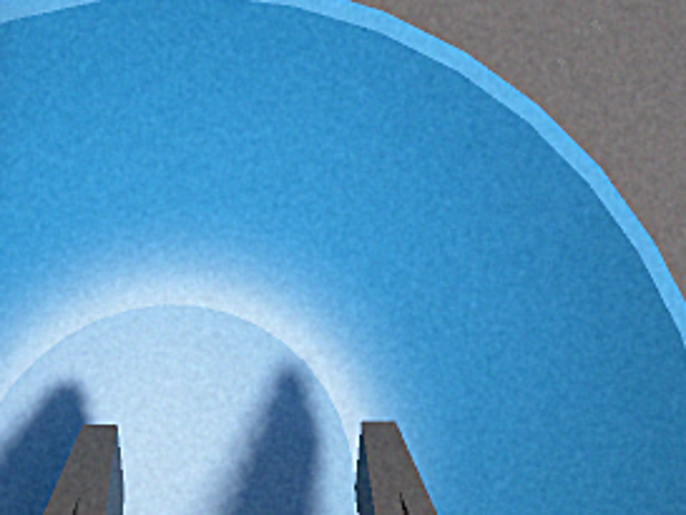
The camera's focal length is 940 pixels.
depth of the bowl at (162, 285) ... 15.1 cm.
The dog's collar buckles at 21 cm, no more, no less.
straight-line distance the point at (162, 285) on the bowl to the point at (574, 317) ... 6.4 cm.
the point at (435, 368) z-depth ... 16 cm.
